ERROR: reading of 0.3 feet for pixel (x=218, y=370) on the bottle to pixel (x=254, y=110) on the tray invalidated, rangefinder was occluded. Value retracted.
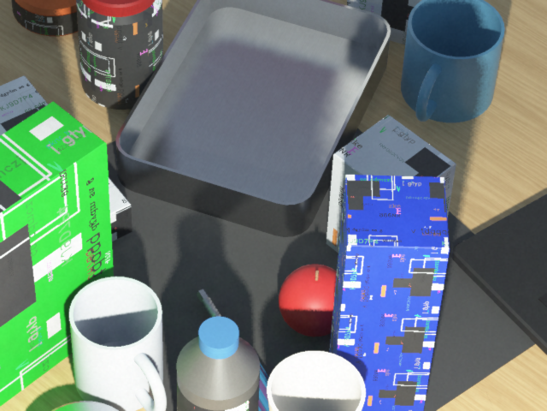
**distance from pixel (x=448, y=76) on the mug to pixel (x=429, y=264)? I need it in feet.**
1.2 feet

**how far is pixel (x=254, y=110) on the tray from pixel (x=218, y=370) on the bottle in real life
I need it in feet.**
1.3 feet

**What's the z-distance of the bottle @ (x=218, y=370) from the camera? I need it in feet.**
4.5 feet

